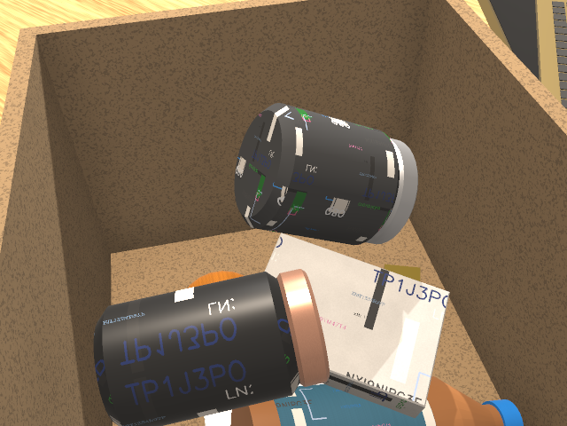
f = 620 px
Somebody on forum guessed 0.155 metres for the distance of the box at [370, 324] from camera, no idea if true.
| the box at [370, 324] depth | 0.359 metres. |
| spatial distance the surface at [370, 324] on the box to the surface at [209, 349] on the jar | 0.114 metres. |
